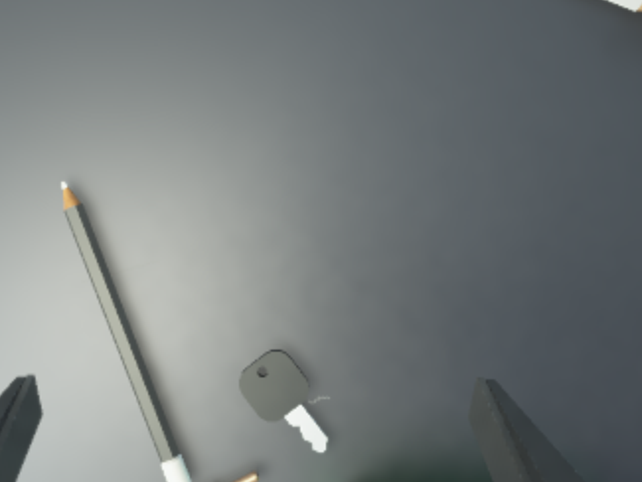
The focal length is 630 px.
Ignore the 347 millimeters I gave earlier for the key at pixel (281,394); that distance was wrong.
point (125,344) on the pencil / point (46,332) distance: 34 millimeters
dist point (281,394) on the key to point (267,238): 58 millimeters
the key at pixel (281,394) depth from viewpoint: 236 millimeters
